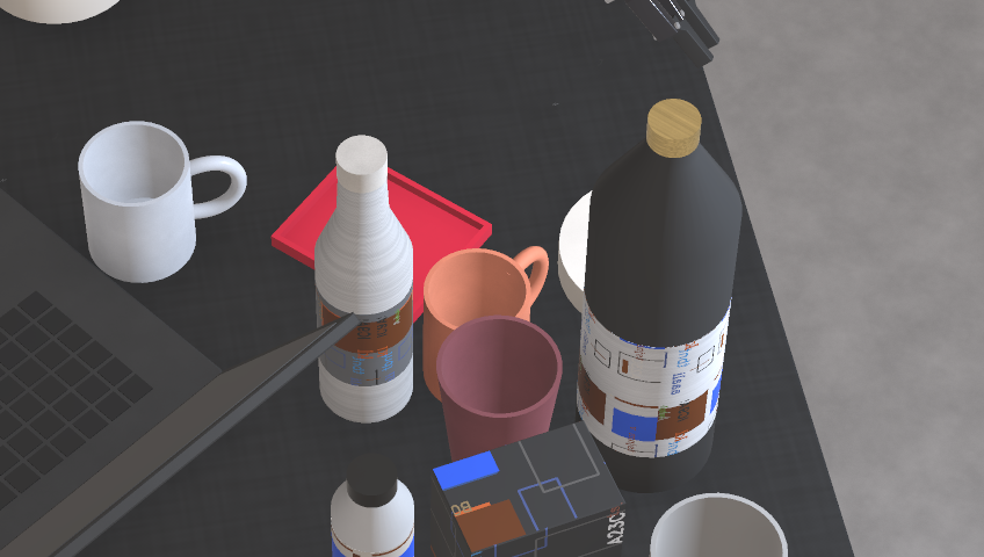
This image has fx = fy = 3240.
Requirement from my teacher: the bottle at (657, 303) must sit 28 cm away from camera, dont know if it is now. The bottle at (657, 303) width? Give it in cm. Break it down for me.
Depth ≈ 190.7 cm
Opposite edges: (583, 290), (730, 301)
Span in the image = √((730 - 583)² + (301 - 290)²) = 147 px
Real span = depth · span in the image / focal length = 190.7 · 147 / 3240 = 8.7 cm
